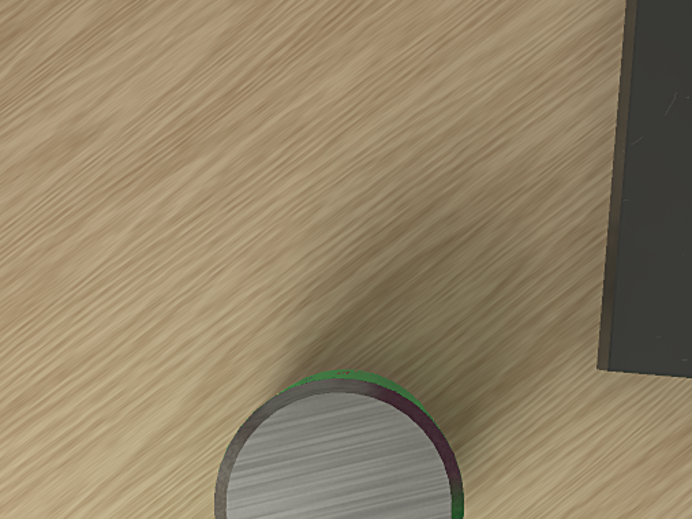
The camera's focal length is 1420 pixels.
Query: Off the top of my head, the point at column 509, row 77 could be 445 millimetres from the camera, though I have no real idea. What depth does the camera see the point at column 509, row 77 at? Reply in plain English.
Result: Somewhere near 531 millimetres.
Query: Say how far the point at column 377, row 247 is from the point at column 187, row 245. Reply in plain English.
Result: My estimate is 71 millimetres.
